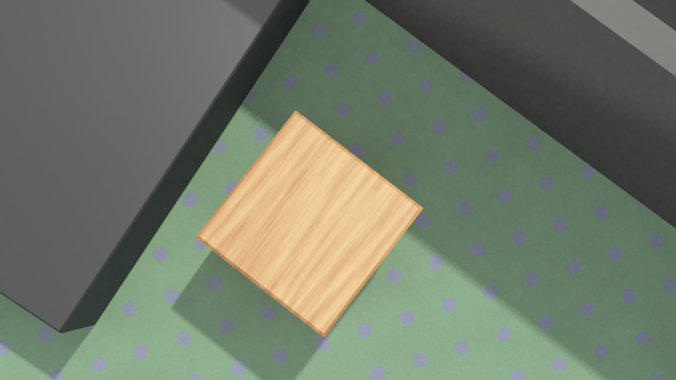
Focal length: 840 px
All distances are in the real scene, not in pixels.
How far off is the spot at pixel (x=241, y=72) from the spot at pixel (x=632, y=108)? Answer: Estimated: 13.8 cm.
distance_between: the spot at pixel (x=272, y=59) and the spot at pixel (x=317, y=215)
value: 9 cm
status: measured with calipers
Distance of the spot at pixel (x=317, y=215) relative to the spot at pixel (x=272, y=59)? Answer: 9 cm, going by the figure you gave.
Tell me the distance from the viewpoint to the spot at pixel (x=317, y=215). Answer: The depth is 28.5 cm.
